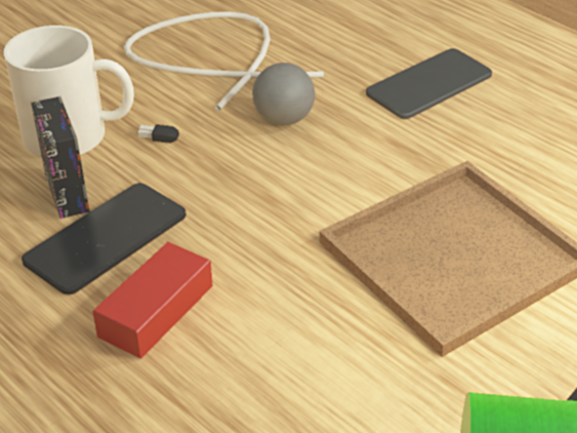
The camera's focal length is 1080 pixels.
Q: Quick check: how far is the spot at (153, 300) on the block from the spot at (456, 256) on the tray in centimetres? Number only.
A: 28.2
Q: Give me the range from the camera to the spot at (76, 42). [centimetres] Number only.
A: 112
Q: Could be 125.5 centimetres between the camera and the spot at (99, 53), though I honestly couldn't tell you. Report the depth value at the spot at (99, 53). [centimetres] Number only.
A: 127.3
